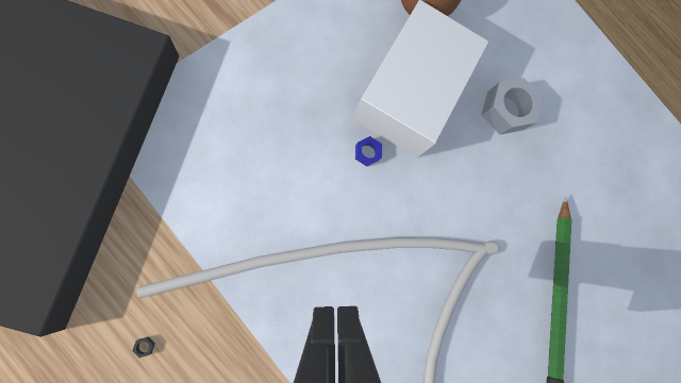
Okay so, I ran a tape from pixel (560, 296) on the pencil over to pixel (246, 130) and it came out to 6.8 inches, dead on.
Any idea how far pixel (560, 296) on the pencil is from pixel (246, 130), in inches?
6.8
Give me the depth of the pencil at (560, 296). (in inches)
8.1
